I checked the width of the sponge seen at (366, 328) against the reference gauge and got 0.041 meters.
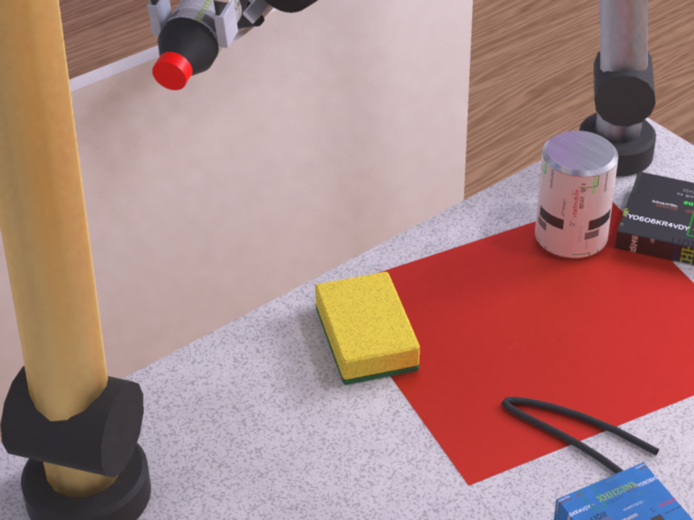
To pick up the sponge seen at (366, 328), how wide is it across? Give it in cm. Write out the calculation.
True size = 4.1 cm (as stated)
No estimate is needed, so the answer is 4.1 cm.
